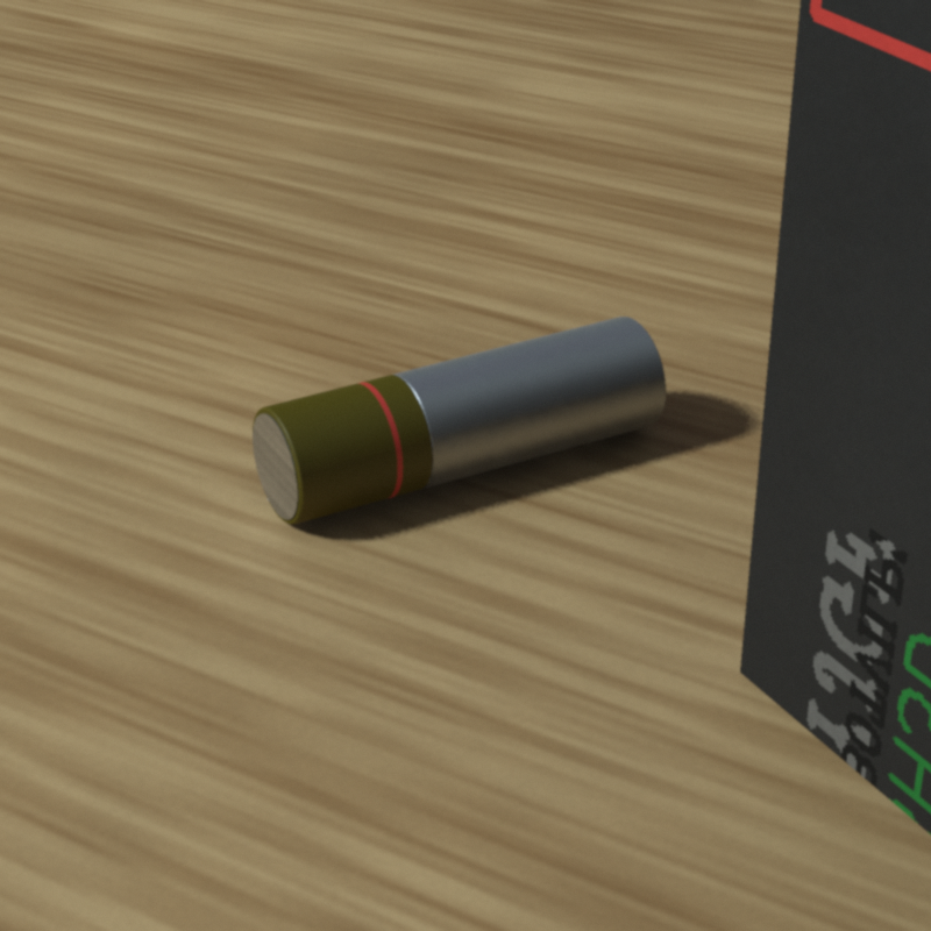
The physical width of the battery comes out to 0.6 inches.
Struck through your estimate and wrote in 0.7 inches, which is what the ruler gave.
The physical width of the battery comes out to 0.7 inches.
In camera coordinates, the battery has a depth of 12 inches.
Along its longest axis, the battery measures 2.6 inches.
